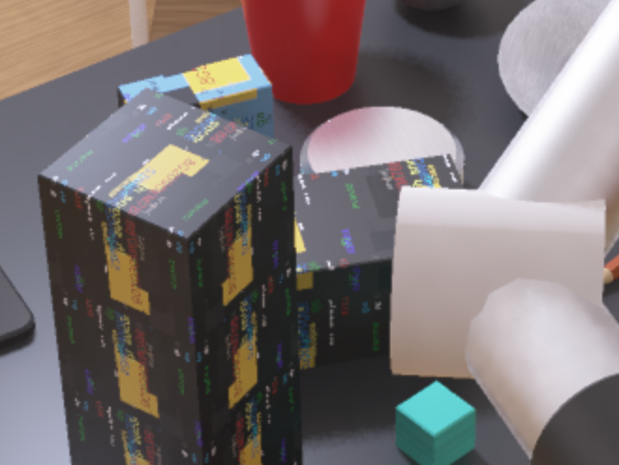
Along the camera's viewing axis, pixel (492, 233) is 774 mm out.
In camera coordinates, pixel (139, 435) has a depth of 1012 mm.
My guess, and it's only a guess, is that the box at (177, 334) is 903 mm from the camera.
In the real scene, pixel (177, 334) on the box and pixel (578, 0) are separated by 503 mm, point to point.
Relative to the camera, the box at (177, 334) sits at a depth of 957 mm.
